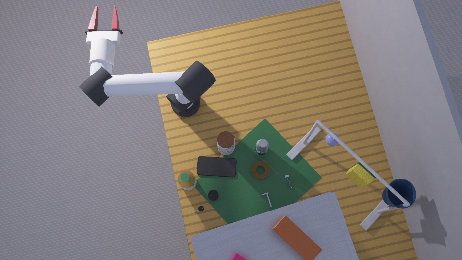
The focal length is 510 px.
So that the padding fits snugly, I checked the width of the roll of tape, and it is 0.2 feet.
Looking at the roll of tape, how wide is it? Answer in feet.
0.2 feet.
